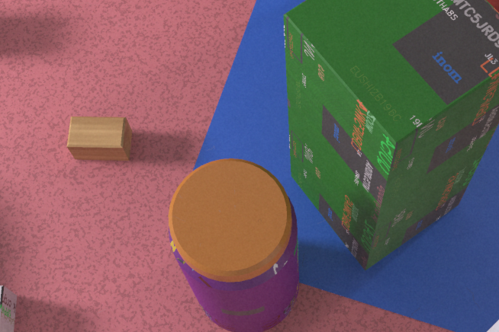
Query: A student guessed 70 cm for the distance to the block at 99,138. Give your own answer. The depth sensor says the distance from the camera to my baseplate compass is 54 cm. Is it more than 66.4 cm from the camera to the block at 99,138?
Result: No.
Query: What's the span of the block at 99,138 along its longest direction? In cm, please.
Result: About 3.9 cm, I think.
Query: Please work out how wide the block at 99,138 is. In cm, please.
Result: I'd put it at 2.7 cm.
